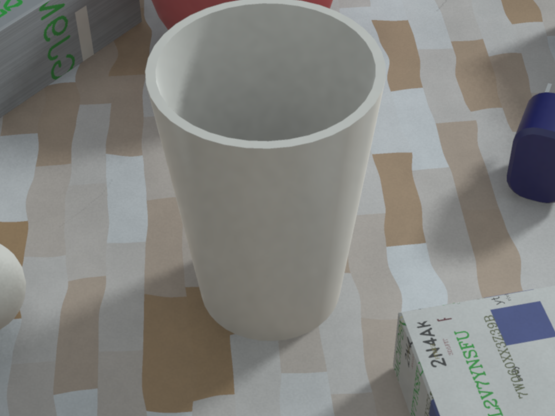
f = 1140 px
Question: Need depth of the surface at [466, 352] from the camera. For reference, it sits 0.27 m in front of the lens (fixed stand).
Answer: 0.27 m.

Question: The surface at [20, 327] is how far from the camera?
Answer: 0.306 m.

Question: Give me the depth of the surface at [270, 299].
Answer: 0.286 m.

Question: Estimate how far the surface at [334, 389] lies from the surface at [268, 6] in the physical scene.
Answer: 0.098 m.

